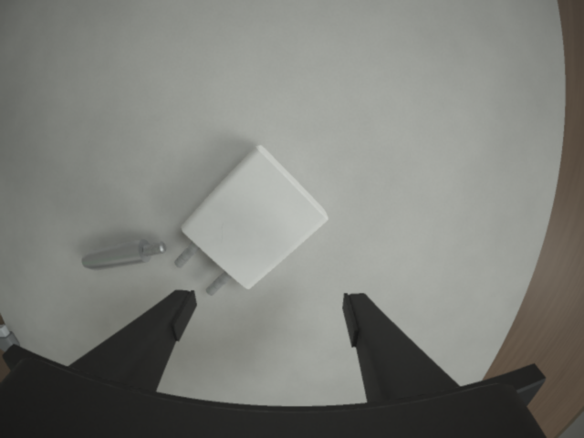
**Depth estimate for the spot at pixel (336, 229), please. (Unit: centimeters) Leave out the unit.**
12.1

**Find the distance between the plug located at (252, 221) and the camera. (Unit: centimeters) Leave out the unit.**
10.4

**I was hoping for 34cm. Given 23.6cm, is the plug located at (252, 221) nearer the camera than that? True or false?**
true

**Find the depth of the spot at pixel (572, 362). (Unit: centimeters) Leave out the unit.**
17.1

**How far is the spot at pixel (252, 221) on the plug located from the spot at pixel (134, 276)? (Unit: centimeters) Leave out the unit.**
7.7

